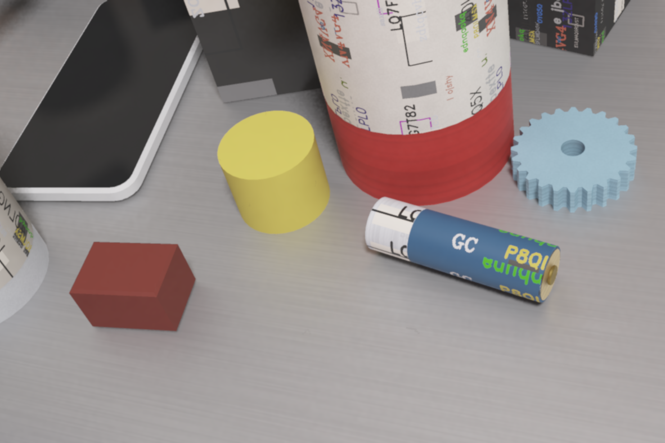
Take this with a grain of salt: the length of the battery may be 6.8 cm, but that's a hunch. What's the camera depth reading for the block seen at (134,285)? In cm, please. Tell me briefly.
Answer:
It's about 31.4 cm away.
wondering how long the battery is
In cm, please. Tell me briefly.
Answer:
My estimate is 7.2 cm.
